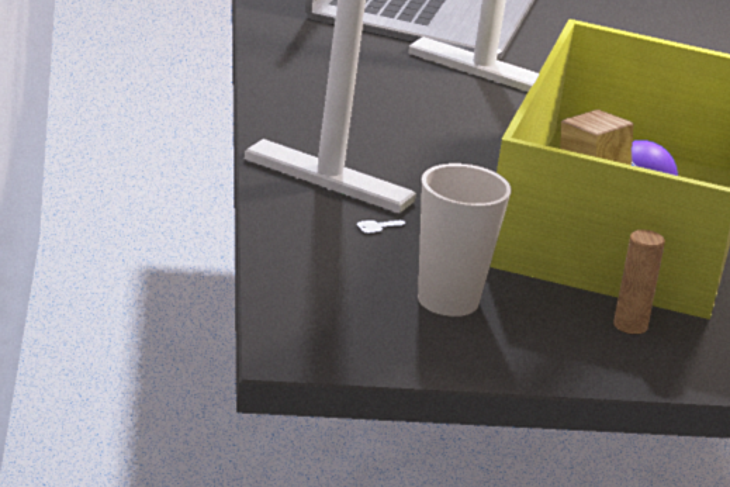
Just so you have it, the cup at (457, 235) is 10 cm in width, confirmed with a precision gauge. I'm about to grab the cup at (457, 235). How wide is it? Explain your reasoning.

True span ~ 10.0 cm (from the question)
Answer: 10.0 cm
